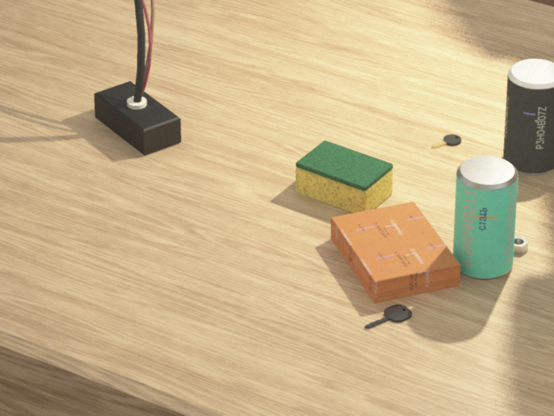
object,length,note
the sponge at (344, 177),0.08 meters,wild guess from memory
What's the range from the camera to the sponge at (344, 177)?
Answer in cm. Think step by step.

Real size ≈ 11.2 cm
Endpoints: (297, 161), (390, 194)
Size in the image = √((390 − 297)² + (194 − 161)²) = 99 px
Focal length ≈ 2480 px
Depth = focal length × real size ÷ size in the image = 2480 × 11.2 ÷ 99 = 280.6 cm
